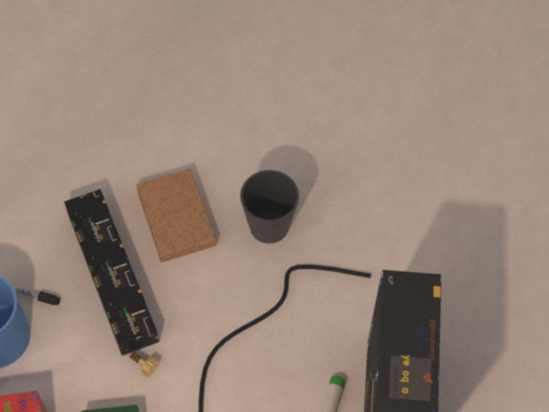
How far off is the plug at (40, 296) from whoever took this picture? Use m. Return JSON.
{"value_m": 1.5}
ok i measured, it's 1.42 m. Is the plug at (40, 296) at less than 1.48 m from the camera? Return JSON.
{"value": true}
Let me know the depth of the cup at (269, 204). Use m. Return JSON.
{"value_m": 1.47}
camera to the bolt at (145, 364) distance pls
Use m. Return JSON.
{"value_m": 1.37}
